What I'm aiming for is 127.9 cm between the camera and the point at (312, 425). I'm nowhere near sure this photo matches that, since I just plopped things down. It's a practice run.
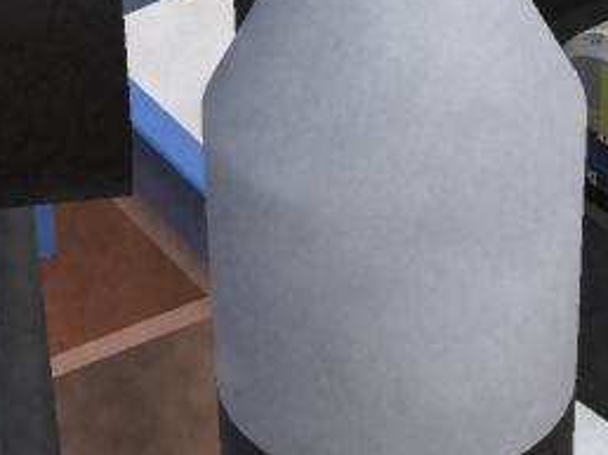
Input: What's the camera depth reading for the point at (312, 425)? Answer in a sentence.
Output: The camera is 65.9 cm from the point at (312, 425).
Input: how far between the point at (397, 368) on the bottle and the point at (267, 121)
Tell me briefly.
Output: Close to 6.4 cm.
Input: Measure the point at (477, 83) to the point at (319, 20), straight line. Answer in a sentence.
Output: My estimate is 3.7 cm.
